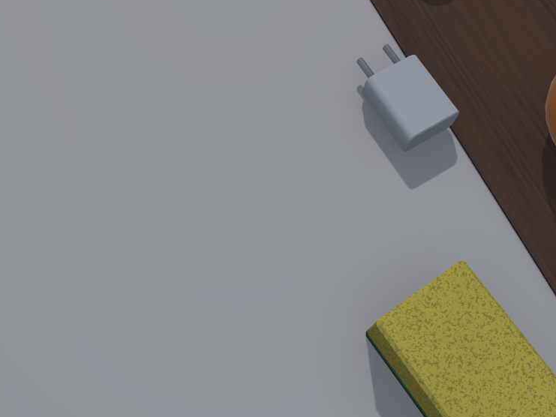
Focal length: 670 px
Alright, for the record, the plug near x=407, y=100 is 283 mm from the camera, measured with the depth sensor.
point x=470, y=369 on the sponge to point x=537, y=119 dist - 126 mm
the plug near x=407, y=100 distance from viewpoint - 283 mm
